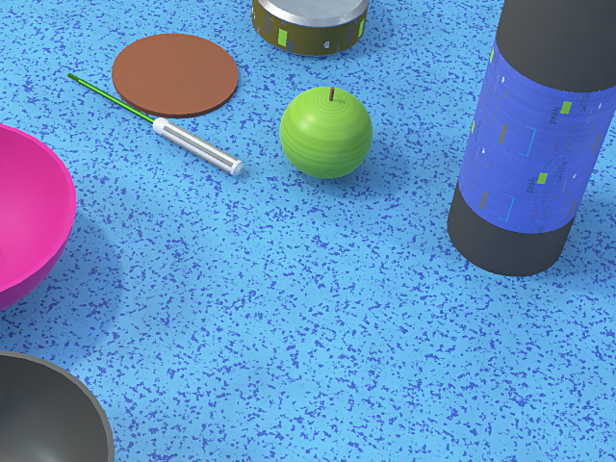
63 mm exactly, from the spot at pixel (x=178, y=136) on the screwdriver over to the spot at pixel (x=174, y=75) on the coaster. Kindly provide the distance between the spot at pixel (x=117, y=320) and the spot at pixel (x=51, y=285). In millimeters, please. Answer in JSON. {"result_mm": 43}
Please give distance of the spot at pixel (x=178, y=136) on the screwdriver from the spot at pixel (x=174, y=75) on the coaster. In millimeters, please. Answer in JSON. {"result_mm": 63}
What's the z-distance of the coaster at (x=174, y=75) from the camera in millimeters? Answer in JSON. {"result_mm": 755}
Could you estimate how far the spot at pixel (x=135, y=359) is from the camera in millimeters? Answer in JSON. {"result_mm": 606}
